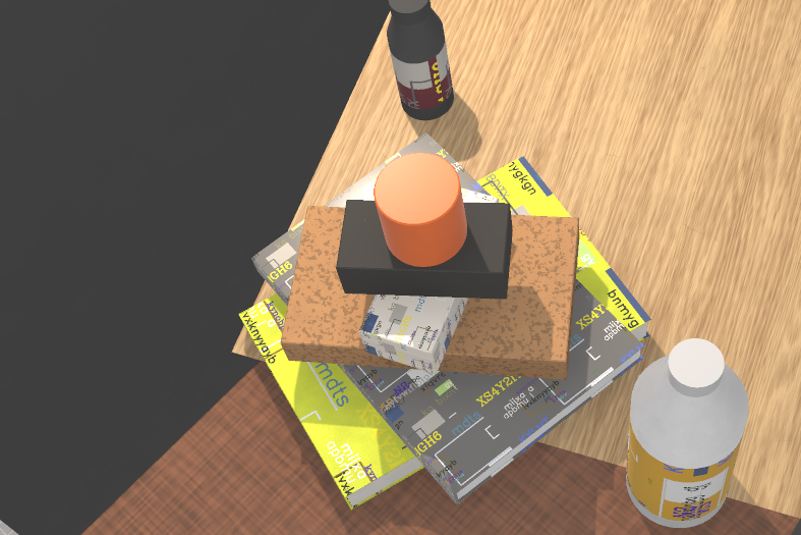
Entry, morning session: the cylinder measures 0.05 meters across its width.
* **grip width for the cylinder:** 0.05 meters.
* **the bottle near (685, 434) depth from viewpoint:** 0.72 meters.
